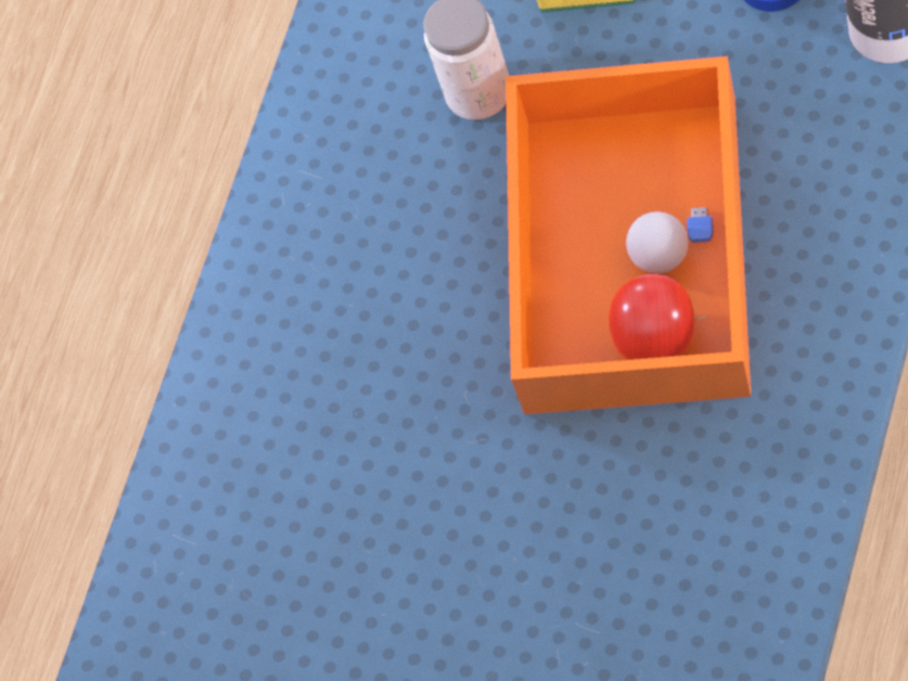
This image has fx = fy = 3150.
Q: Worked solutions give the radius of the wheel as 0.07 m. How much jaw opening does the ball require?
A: Just about 0.05 m.
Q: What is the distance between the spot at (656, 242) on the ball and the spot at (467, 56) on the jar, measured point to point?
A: They're about 0.24 m apart.
